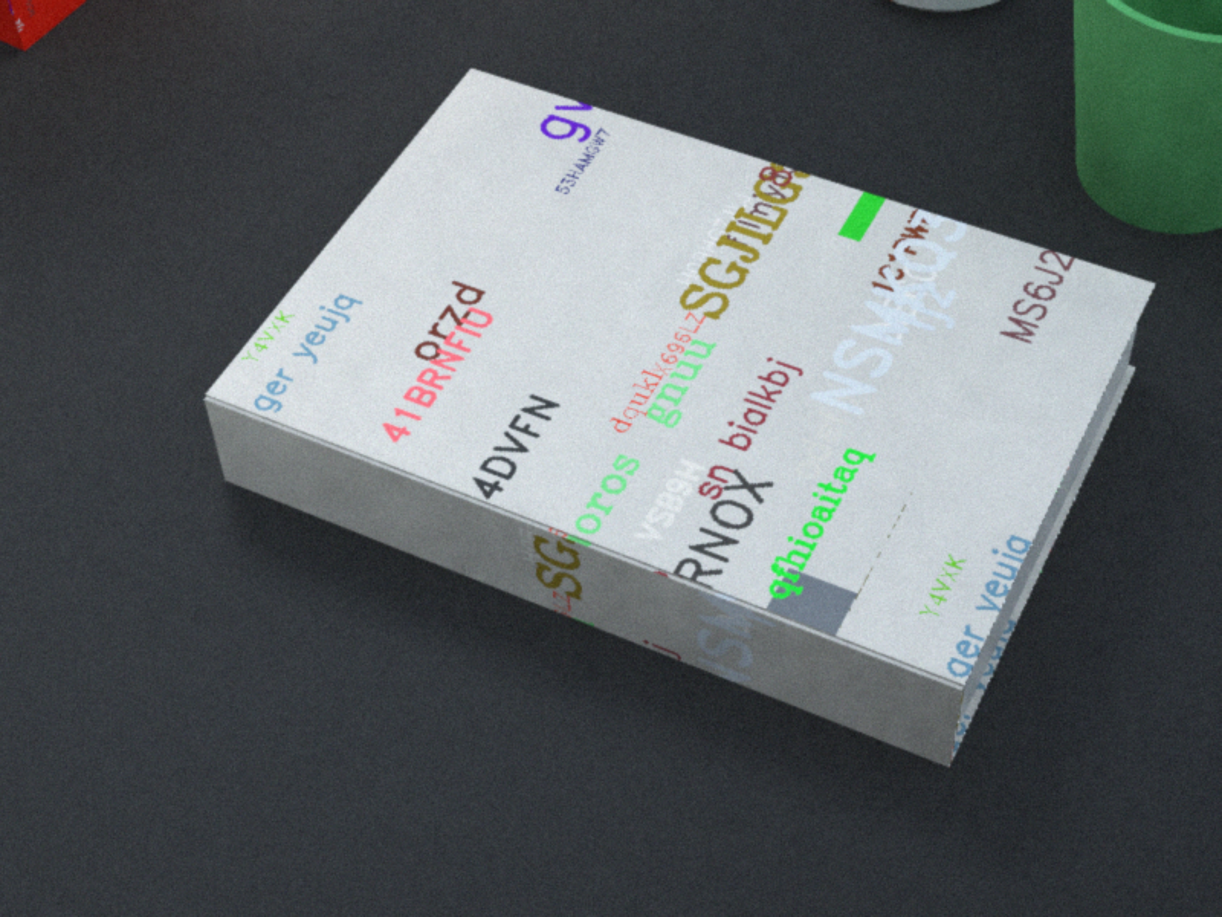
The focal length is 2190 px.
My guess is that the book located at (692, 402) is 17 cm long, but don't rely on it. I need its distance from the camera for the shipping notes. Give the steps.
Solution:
Real size ≈ 21.3 cm
Edges: (331, 240), (1058, 528)
Size in pixels = √((1058 − 331)² + (528 − 240)²) = 782 px
Depth = focal length × real size ÷ size in pixels = 2190 × 21.3 ÷ 782 = 59.7 cm
